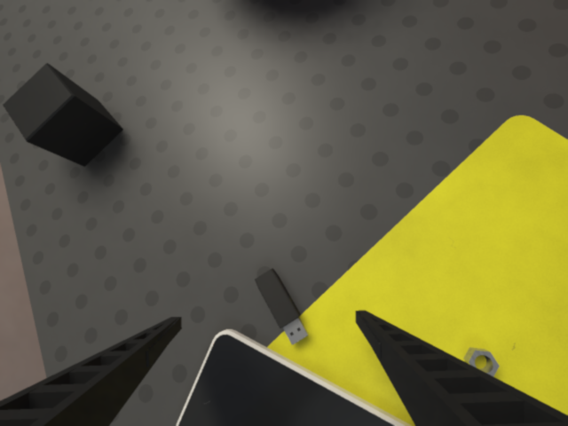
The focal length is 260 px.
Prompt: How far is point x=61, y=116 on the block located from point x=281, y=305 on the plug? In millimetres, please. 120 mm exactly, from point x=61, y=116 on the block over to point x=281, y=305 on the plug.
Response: 120

